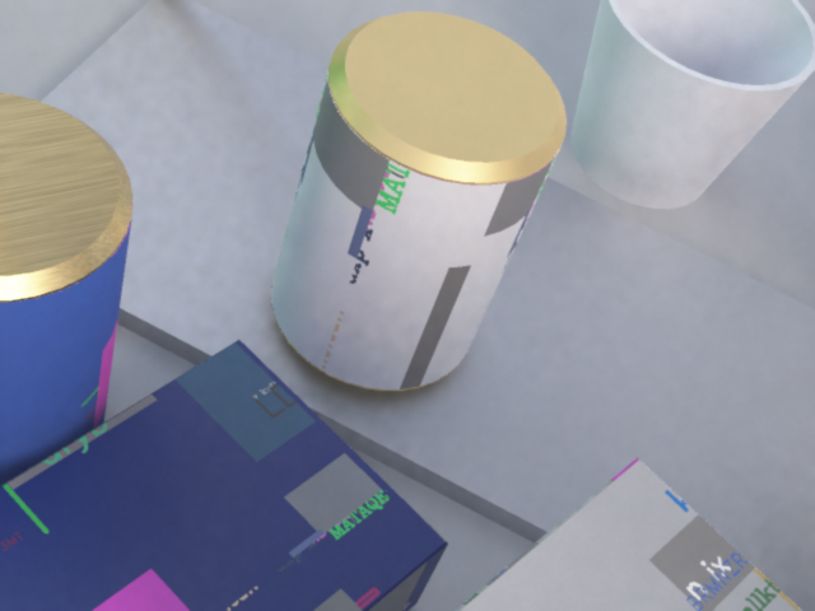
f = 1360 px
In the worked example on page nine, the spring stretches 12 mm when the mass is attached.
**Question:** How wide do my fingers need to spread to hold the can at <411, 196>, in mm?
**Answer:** 71 mm.

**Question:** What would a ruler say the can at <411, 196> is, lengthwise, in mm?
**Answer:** 126 mm.

